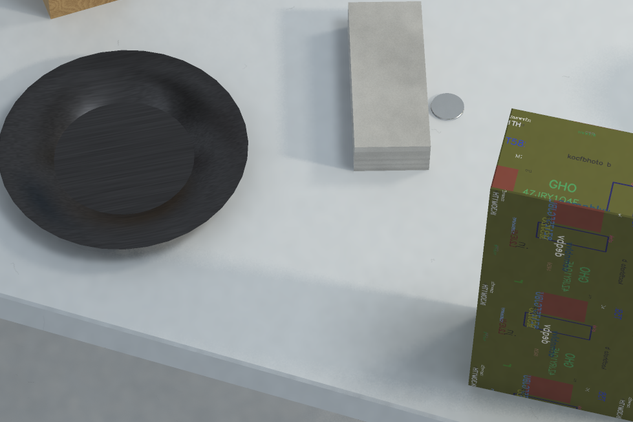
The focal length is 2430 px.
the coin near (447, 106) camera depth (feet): 5.4
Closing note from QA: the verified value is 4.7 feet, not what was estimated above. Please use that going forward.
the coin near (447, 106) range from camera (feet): 4.7
